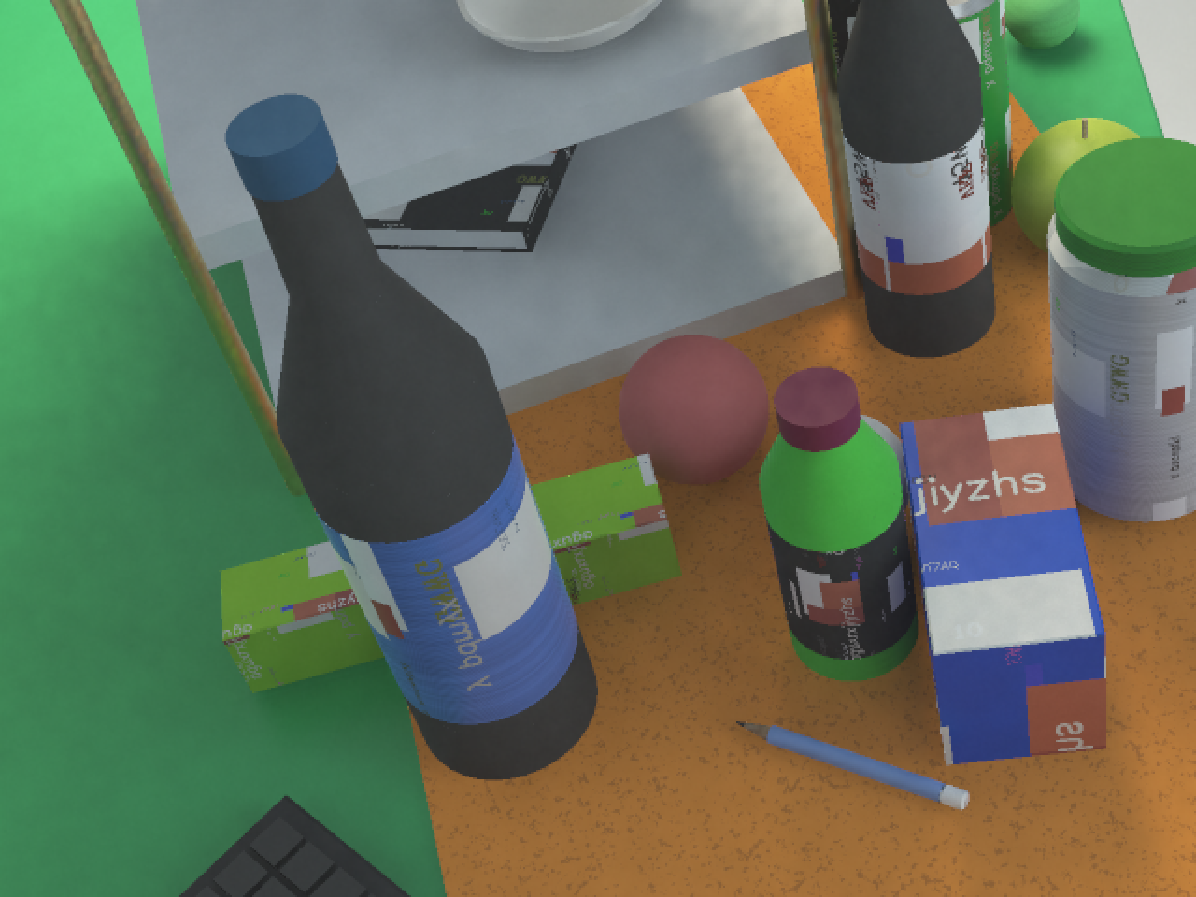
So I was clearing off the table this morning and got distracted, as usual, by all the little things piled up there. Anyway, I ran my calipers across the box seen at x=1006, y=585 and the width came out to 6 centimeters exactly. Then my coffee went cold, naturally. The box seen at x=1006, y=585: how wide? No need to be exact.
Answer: 6 centimeters
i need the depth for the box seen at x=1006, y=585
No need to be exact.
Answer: about 66 centimeters
